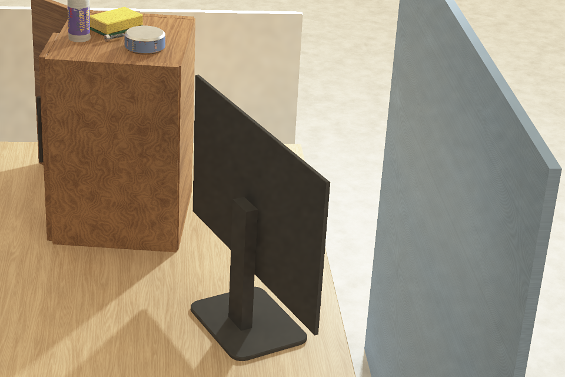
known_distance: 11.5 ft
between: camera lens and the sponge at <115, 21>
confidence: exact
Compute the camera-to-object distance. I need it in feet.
11.5 ft.

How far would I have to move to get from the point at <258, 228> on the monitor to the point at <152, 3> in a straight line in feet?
Approximately 17.3 ft.

